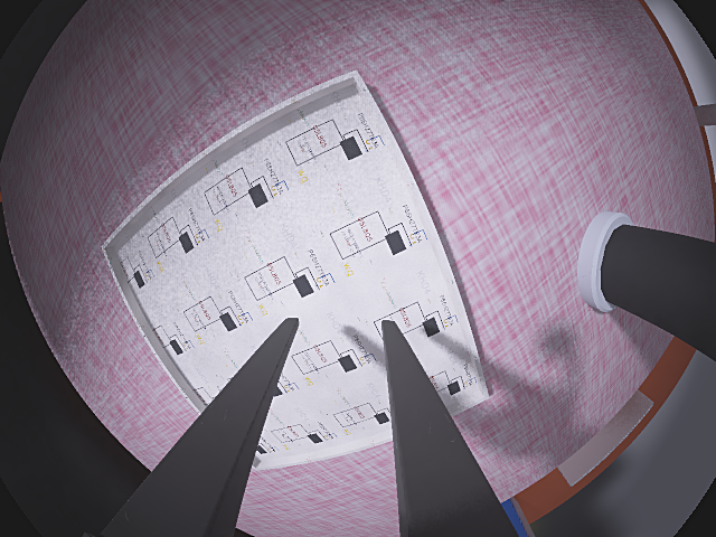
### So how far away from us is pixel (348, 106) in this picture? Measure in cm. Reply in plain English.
Pixel (348, 106) sits about 13.1 centimeters away.

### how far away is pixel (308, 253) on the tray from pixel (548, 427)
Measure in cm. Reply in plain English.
It's about 32.9 centimeters.

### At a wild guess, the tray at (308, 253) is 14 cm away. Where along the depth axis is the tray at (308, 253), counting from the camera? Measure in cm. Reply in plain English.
Roughly 15 centimeters from the viewpoint.

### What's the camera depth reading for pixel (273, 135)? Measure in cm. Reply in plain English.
Pixel (273, 135) sits about 13.4 centimeters away.

